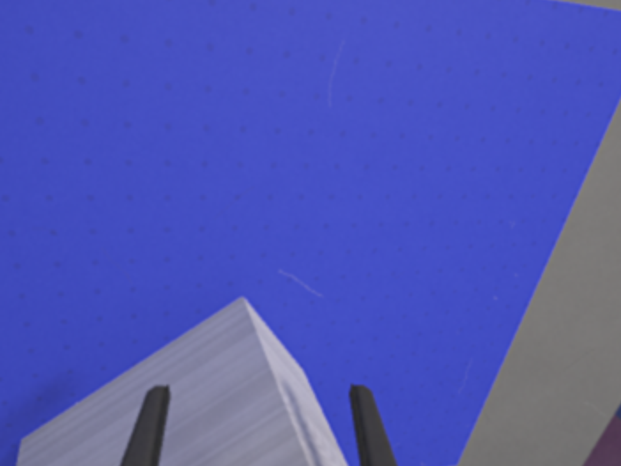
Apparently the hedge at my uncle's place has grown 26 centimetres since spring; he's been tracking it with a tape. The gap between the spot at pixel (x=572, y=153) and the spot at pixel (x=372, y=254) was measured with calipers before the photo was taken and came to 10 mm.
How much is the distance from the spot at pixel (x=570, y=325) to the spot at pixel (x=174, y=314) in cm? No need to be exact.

Looks like 22 centimetres.

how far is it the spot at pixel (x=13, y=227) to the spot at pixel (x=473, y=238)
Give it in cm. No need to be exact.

I get 18 centimetres.

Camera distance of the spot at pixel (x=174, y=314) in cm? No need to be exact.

It's 18 centimetres away.

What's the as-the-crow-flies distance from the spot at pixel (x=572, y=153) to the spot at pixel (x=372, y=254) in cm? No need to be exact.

About 10 centimetres, going by the photo. Is 10 mm a typo?

